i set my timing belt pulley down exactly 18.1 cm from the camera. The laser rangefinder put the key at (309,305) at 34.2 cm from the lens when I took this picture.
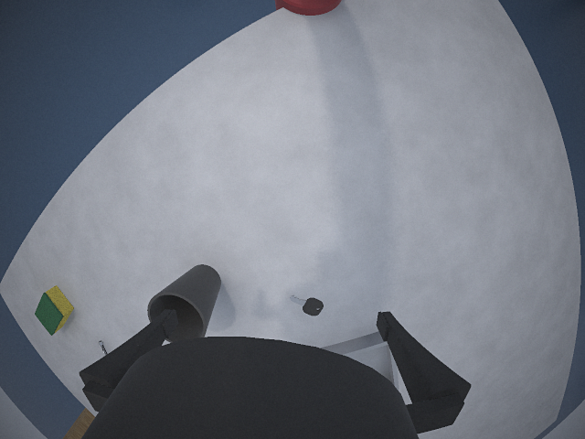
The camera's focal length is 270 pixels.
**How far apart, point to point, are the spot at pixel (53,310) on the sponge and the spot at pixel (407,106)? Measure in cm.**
62.8

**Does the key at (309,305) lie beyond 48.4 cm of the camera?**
No.

